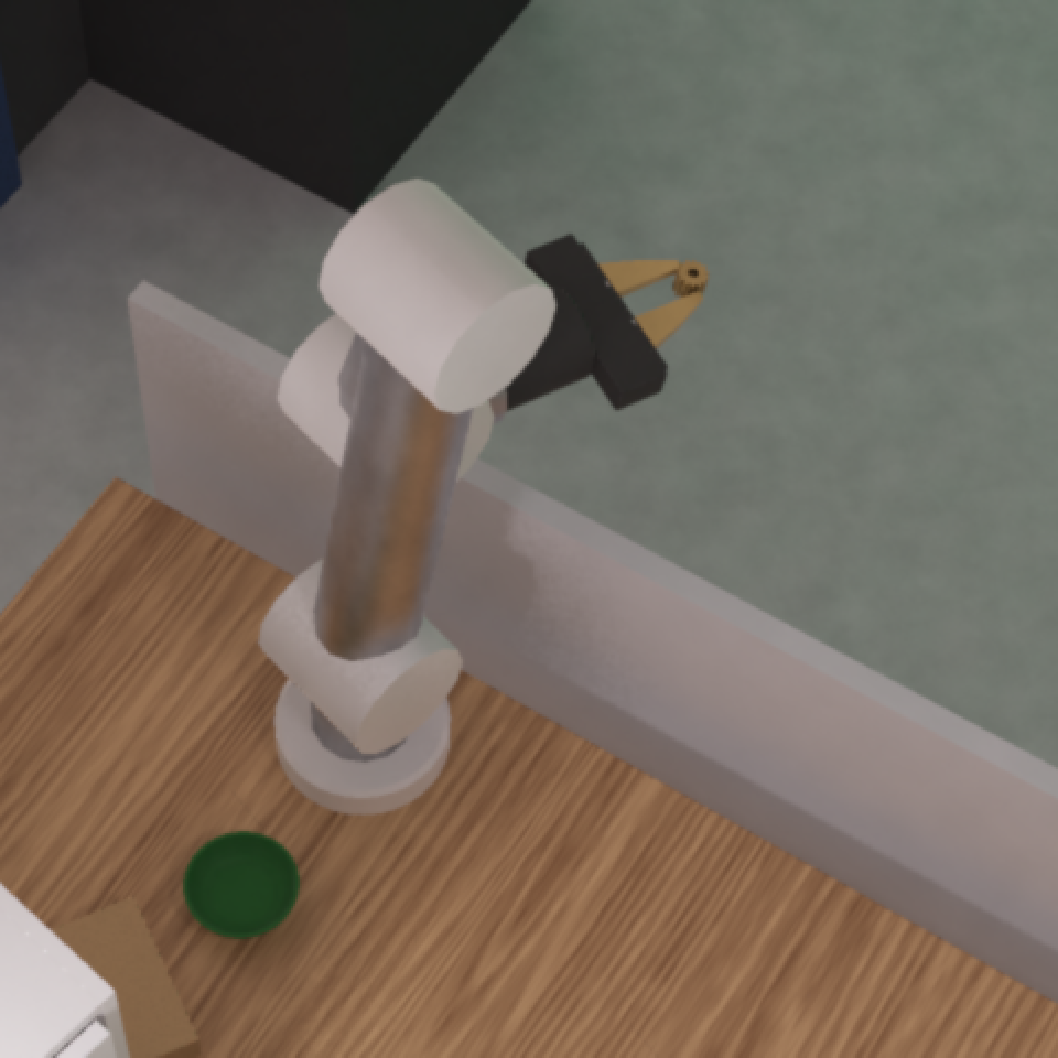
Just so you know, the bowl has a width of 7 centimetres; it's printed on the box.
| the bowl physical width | 7 centimetres |
